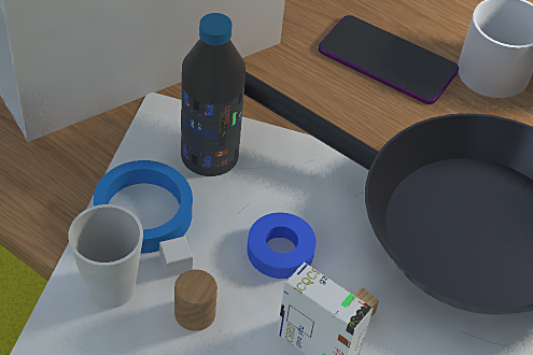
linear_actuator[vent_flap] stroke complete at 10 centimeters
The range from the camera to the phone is 118.2 centimeters.
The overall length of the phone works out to 14.9 centimeters.
